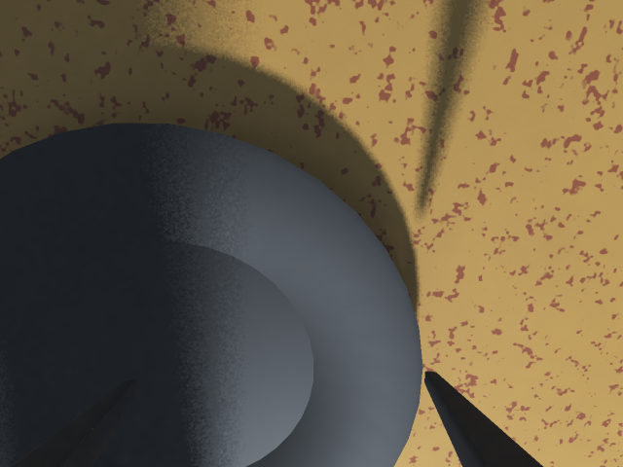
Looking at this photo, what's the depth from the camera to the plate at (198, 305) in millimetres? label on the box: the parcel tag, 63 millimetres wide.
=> 137 millimetres
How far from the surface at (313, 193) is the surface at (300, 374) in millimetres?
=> 80 millimetres
